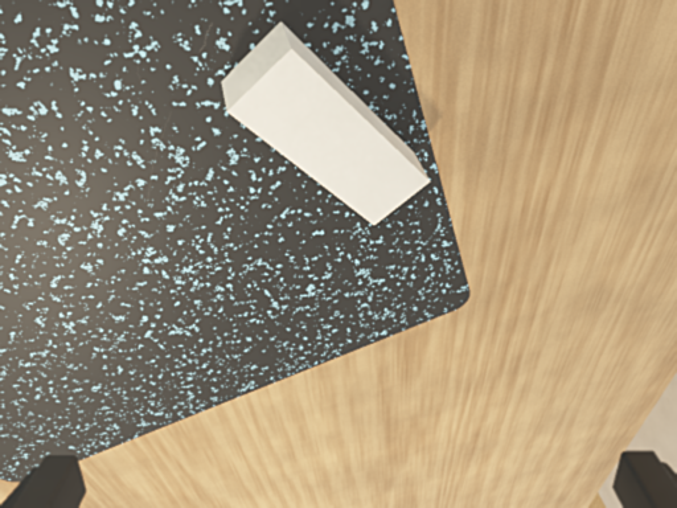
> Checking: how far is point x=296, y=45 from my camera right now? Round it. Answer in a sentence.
The depth is 0.19 metres.
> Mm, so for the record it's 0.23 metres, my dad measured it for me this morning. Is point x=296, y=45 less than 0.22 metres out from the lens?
no
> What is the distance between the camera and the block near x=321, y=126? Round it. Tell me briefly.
Depth: 0.25 metres.
